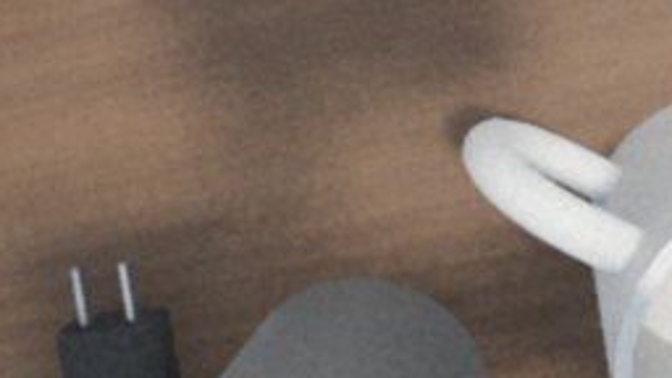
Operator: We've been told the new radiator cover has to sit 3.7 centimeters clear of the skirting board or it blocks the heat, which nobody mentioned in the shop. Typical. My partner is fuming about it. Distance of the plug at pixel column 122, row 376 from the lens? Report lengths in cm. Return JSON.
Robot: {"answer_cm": 28.6}
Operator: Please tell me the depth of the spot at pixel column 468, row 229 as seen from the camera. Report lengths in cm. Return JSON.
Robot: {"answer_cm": 27.9}
